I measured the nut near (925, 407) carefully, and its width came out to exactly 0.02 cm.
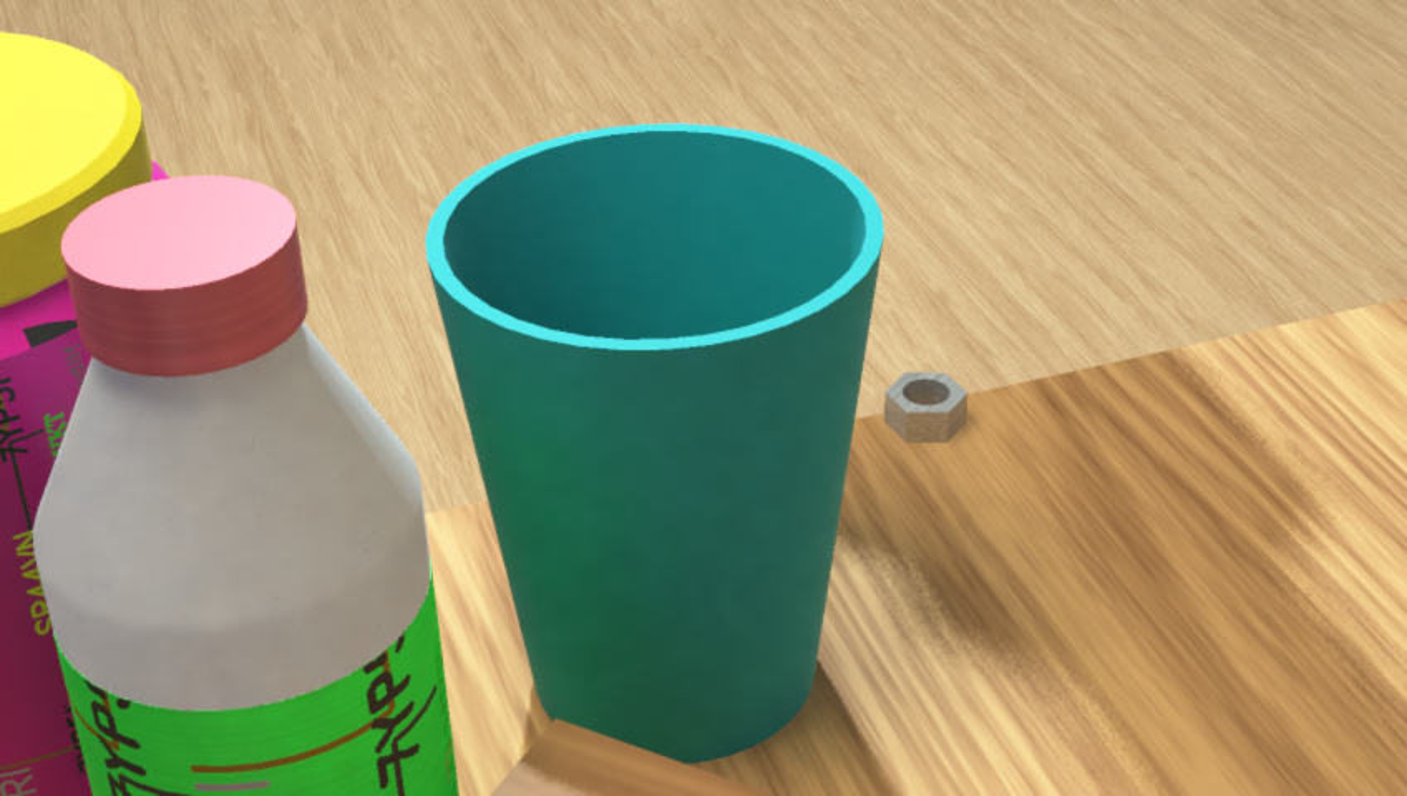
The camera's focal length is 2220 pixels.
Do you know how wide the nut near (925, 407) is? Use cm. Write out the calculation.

0.02 cm can't be right, so I'll go by the picture.
Distance ≈ 49.7 cm
Endpoints: (885, 407), (966, 407)
Span in pixels = 966 - 885 = 81 px
Actual span = distance · span in pixels / focal length = 49.7 · 81 / 2220 = 1.8 cm
